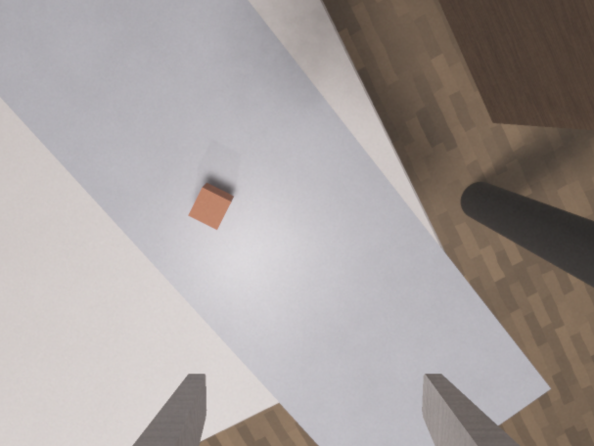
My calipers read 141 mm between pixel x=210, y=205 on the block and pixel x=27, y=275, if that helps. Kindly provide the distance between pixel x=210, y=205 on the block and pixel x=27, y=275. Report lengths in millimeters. 141
